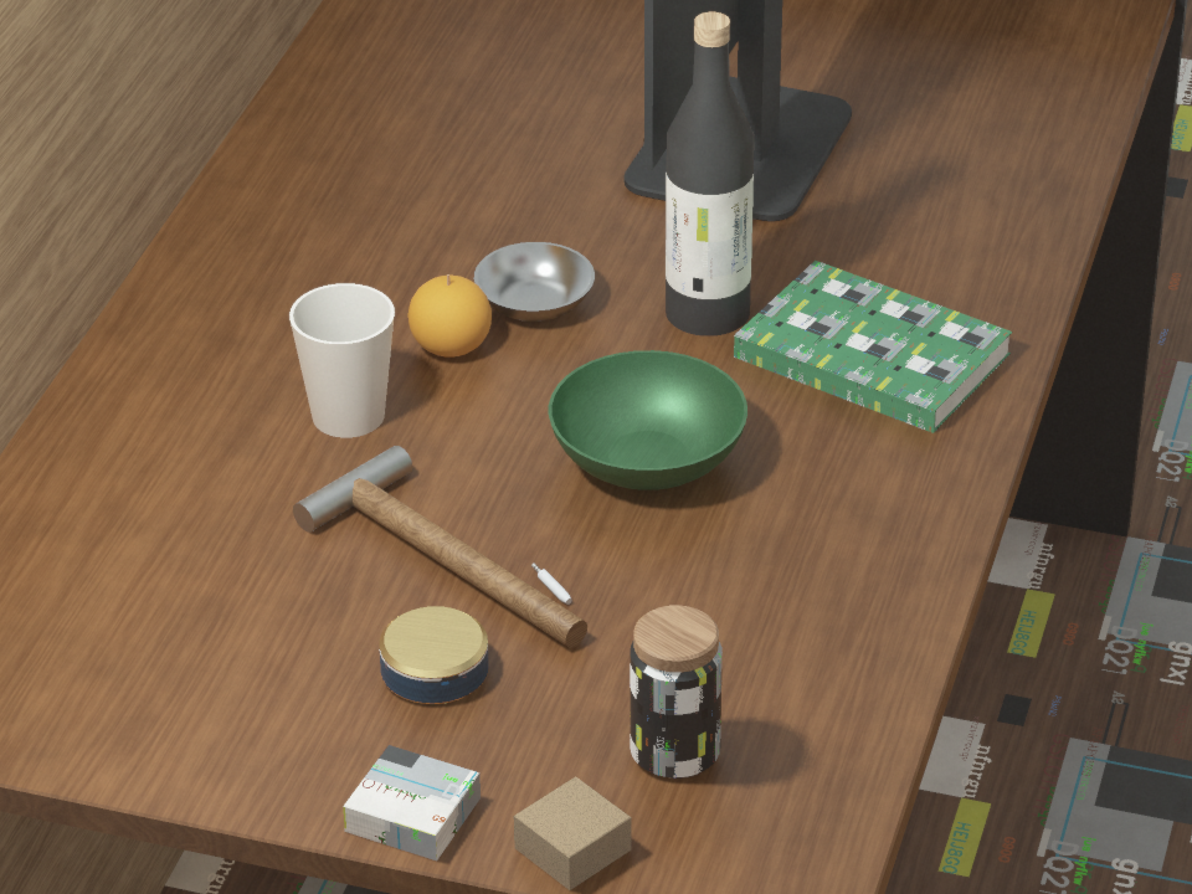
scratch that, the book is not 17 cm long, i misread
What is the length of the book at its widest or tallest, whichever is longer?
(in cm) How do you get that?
Distance from the camera: about 308.0 cm
Opposite edges: (765, 307), (979, 384)
Size in pixels = sqrt((979 - 765)^2 + (384 - 307)^2) = 227 px
Focal length: about 3510 px
True size = distance from the camera * size in pixels / focal length = 308.0 * 227 / 3510 = 19.9 cm
